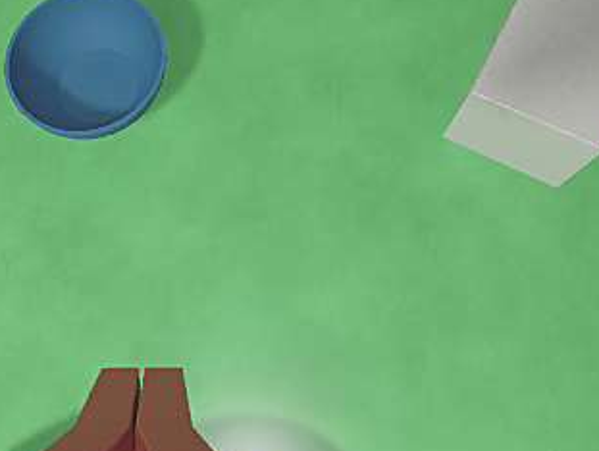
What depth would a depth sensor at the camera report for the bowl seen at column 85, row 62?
18.5 in
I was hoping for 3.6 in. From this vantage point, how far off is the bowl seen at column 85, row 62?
18.5 in
